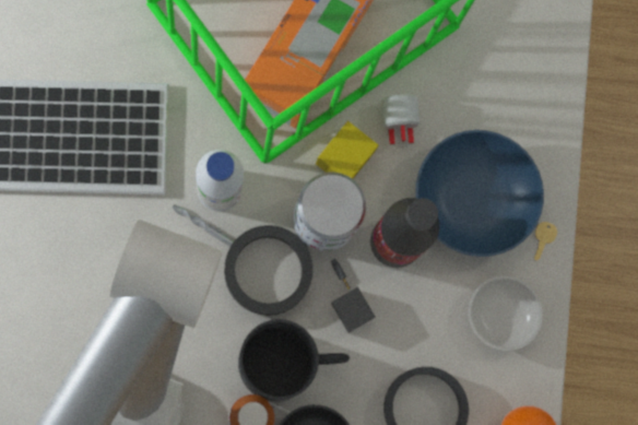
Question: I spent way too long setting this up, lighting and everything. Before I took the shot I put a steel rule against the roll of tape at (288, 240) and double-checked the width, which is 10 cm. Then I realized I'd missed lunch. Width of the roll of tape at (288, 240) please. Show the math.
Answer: Physical span ≈ 10.0 cm (your figure)
Answer: 10.0 cm
